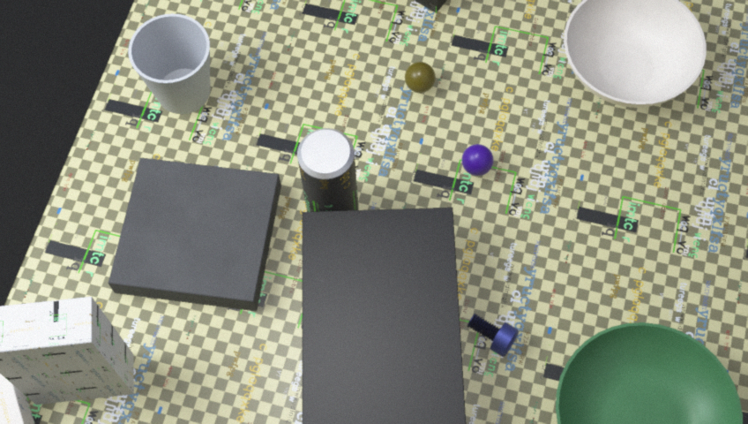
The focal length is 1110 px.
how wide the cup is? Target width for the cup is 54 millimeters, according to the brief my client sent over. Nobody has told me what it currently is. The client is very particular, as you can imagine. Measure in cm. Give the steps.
Depth ≈ 112.8 cm
Opposite edges: (131, 64), (209, 64)
Apparent span = 209 - 131 = 78 px
Real span = depth * apparent span / focal length = 112.8 * 78 / 1110 = 7.9 cm
